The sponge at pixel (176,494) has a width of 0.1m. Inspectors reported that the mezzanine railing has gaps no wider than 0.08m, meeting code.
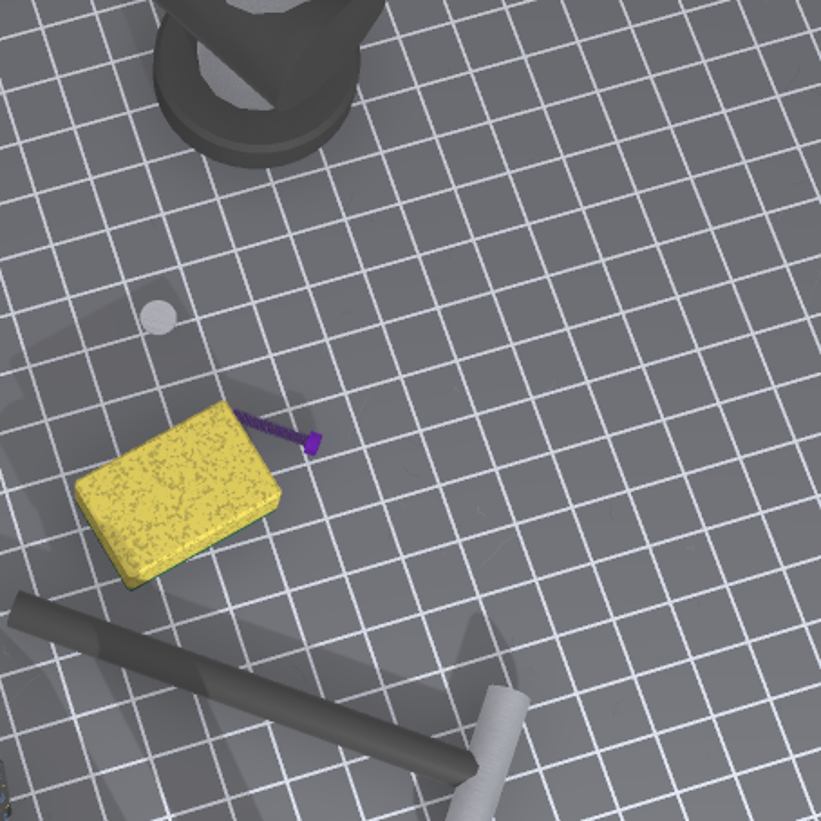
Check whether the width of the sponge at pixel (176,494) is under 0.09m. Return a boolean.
False

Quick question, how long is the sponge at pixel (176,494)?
0.15m

